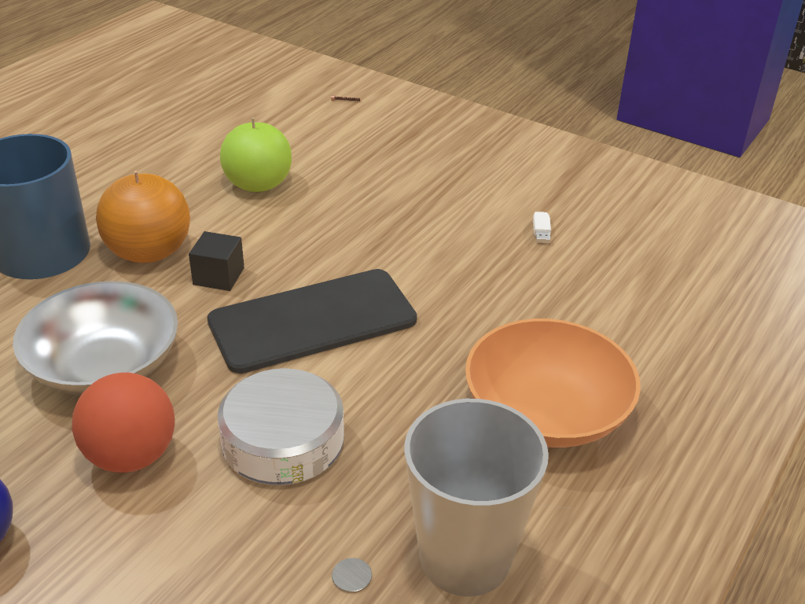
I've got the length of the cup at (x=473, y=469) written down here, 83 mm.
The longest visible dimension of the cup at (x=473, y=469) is 83 mm.
